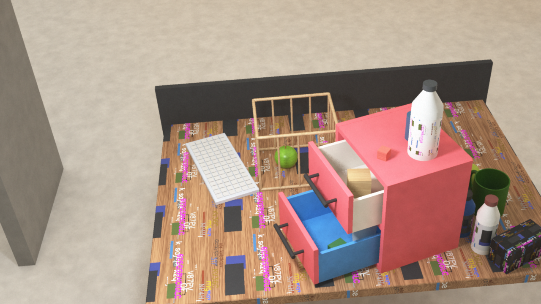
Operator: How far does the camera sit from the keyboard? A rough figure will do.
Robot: Roughly 1.9 metres from the viewpoint.
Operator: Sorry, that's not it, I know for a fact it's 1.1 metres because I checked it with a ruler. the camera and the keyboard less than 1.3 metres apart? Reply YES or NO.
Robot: YES
